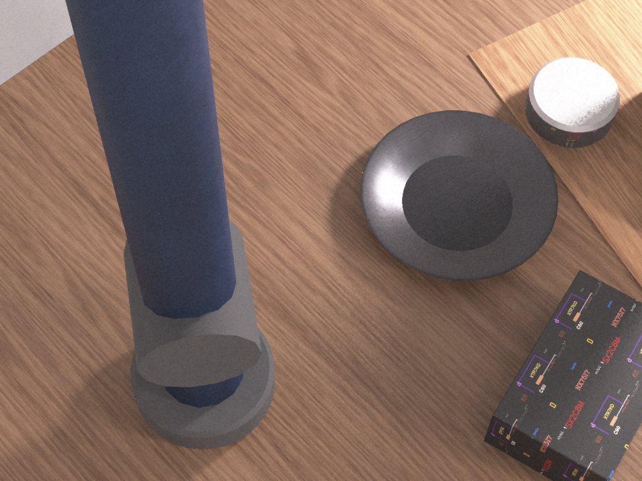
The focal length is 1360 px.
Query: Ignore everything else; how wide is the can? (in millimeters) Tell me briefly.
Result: Just about 83 mm.
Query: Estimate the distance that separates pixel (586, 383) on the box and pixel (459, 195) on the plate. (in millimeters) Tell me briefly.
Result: I get 234 mm.
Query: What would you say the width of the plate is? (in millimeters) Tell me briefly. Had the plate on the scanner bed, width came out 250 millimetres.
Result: 250 mm wide.
